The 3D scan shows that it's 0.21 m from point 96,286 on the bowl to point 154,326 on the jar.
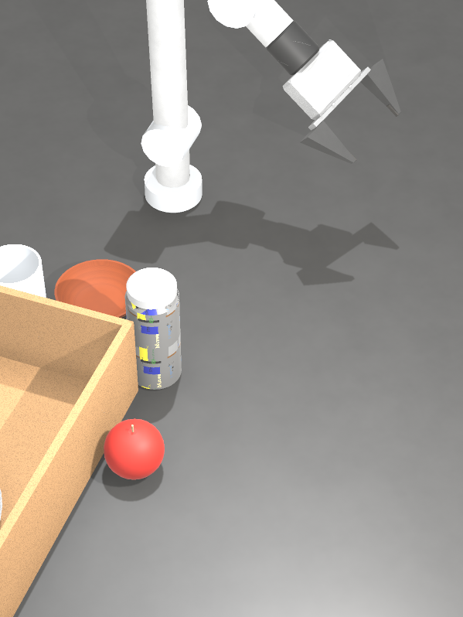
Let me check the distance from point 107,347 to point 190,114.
0.36 m.
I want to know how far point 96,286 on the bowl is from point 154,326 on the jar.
0.21 m.
